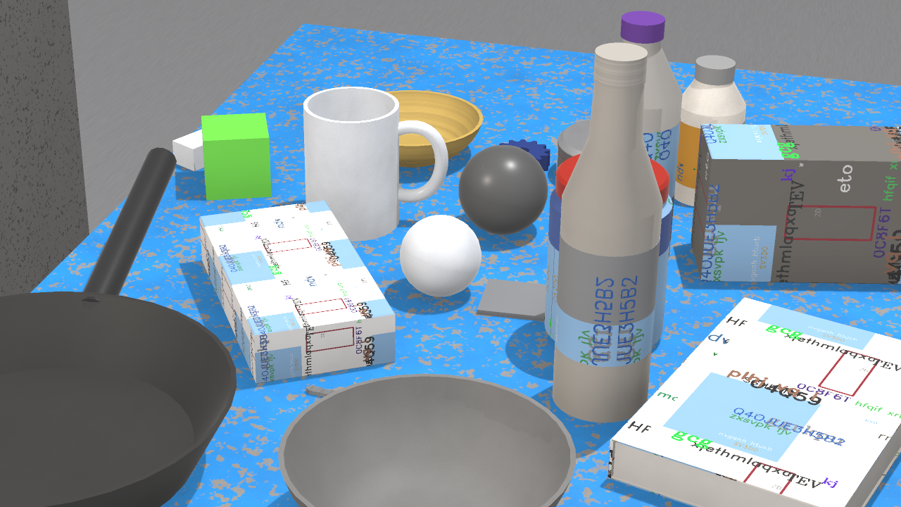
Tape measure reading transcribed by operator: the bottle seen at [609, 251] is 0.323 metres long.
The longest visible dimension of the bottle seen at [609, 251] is 0.323 metres.
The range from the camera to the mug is 1.707 metres.
